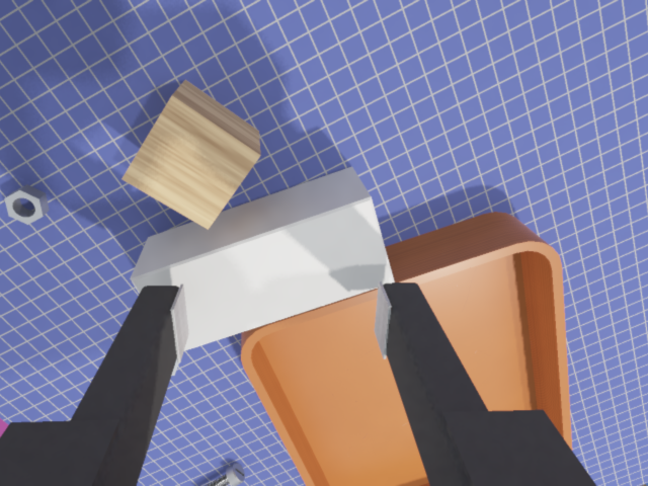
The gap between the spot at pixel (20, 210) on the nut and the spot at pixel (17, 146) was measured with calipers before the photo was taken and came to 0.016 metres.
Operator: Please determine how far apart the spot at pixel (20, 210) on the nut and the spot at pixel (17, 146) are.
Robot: 0.016 metres
